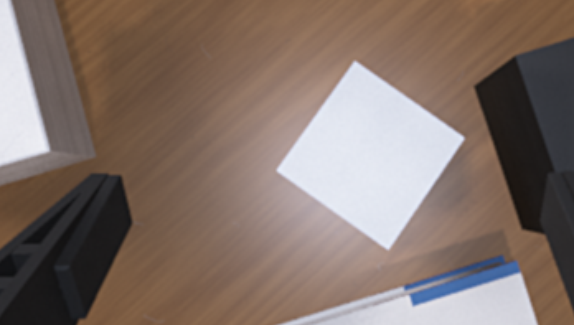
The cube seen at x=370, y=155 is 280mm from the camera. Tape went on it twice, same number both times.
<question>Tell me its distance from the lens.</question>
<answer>From what you told me, 280mm.</answer>
